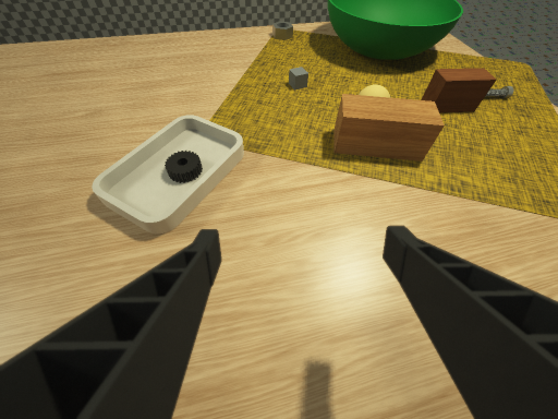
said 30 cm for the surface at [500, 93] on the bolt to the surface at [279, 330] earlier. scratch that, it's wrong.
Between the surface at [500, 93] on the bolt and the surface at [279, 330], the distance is 41.9 cm.
